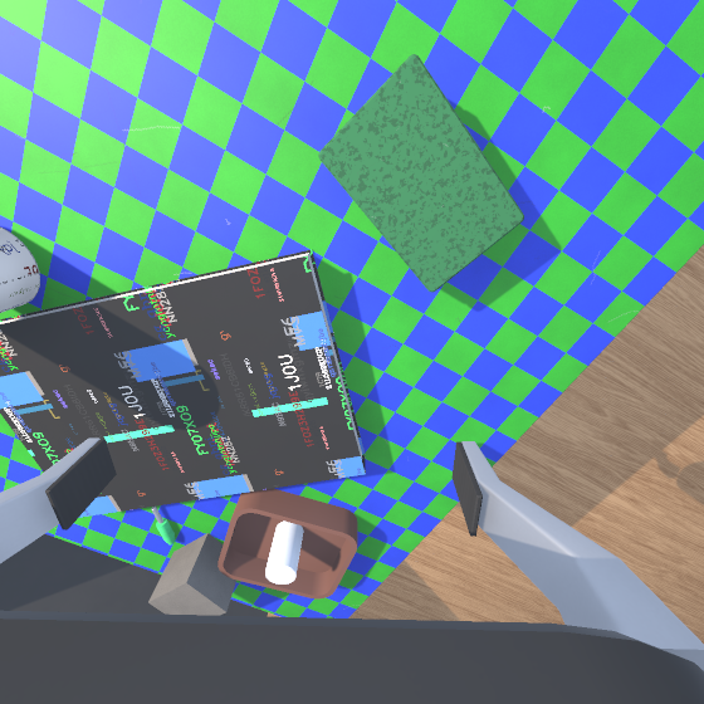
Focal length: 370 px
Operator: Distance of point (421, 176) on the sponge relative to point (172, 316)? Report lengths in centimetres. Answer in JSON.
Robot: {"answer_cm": 16.3}
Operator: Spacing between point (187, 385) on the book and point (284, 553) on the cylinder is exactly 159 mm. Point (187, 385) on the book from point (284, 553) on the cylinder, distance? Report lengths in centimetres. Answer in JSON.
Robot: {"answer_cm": 15.9}
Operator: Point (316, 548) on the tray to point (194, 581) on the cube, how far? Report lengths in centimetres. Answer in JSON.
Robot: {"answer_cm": 10.4}
